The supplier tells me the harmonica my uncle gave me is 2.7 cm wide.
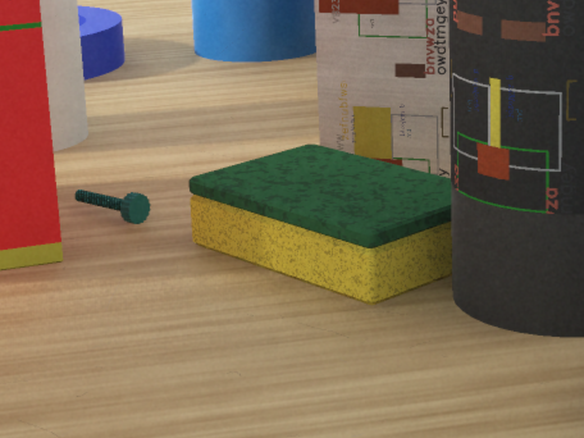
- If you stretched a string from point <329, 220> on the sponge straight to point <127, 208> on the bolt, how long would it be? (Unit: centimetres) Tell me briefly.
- Around 11.3 cm, point to point.
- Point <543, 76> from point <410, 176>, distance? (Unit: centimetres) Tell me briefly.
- Estimated: 11.2 cm.
